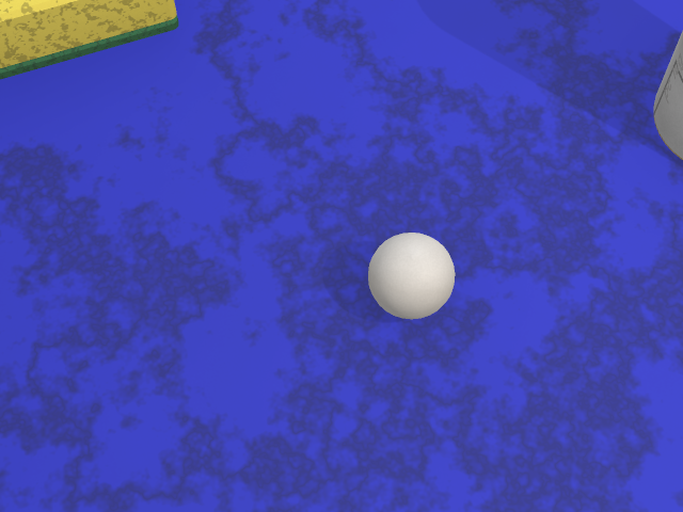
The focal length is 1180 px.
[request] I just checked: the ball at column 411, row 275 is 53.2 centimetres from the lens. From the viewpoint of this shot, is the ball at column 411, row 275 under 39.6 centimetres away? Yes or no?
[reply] no
